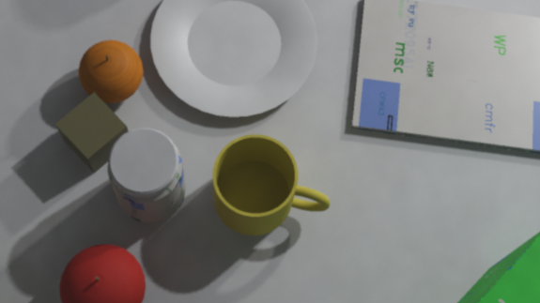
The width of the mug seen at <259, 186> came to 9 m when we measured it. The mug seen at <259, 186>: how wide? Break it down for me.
9 m can't be right, so I'll go by the picture.
Distance ≈ 91.0 cm
Edge pixels: (214, 200), (297, 168)
Apparent size = √((297 − 214)² + (200 − 168)²) = 89 px
Focal length ≈ 940 px
Actual size = distance × apparent size / focal length = 91.0 × 89 / 940 = 8.6 cm
